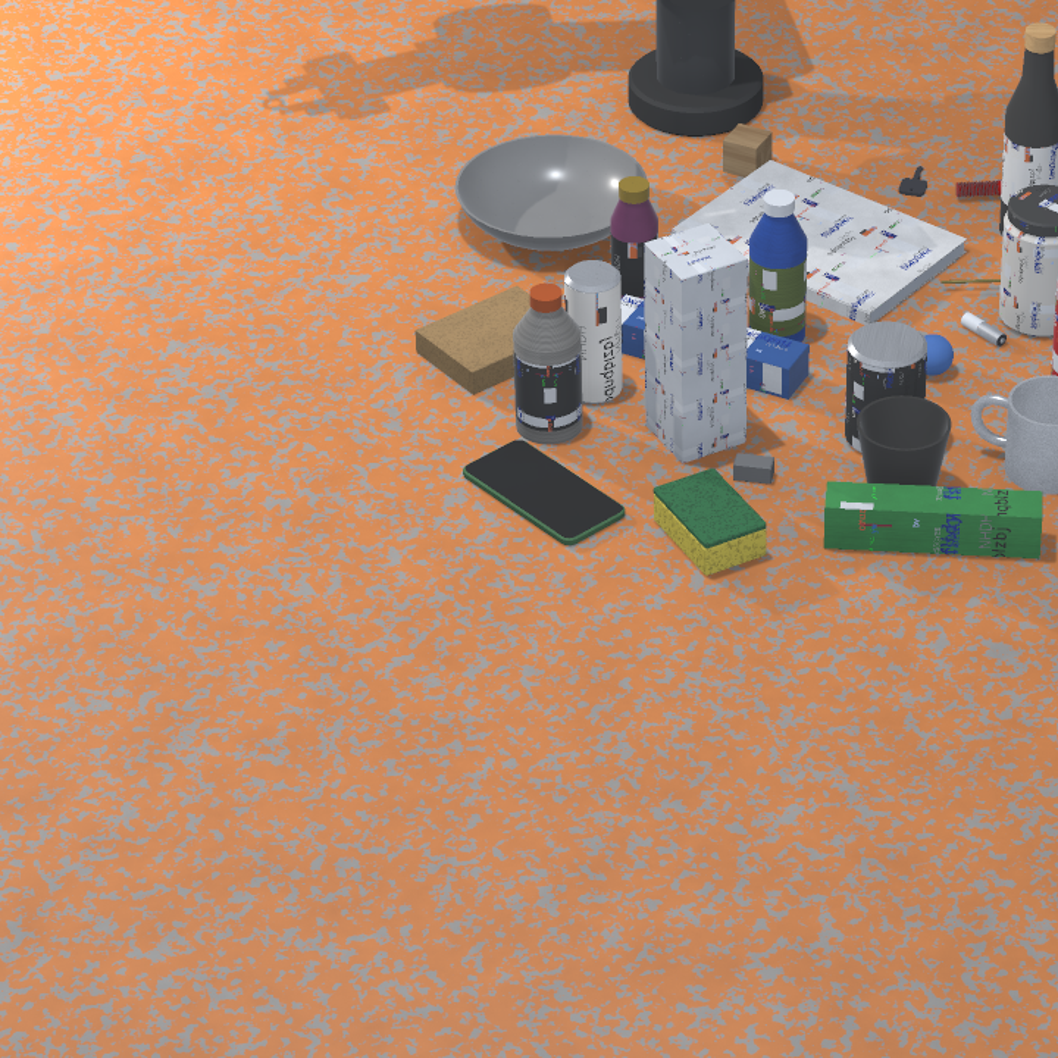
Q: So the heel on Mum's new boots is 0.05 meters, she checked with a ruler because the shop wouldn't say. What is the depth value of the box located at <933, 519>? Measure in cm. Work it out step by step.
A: Physical size ≈ 6.0 cm
Endpoints: (931, 553), (934, 487)
Size in pixels = √((934 − 931)² + (553 − 487)²) = 66 px
Focal length ≈ 4020 px
Depth = focal length × physical size ÷ size in pixels = 4020 × 6.0 ÷ 66 = 365.5 cm
